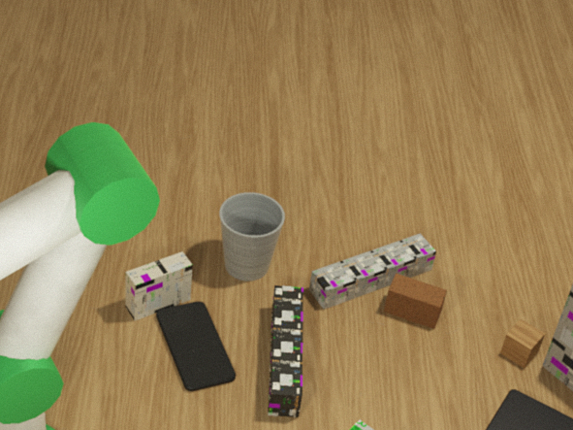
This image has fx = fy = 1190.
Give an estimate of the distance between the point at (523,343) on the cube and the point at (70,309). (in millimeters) 662mm
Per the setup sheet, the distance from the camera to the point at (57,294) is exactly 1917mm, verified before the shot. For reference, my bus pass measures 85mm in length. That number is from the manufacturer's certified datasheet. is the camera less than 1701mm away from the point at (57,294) nope
